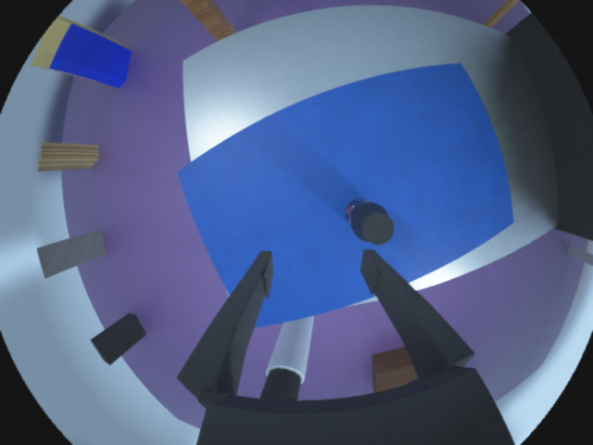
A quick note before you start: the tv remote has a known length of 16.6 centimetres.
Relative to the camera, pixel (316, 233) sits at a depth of 30 centimetres.
